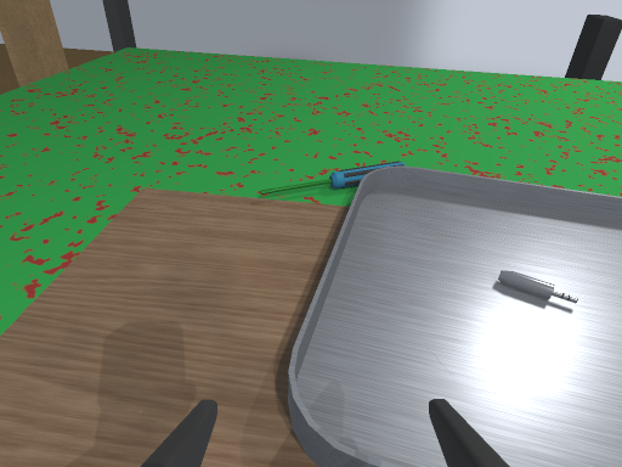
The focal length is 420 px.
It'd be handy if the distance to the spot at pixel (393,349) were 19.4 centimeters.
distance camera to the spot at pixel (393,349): 22 centimeters.
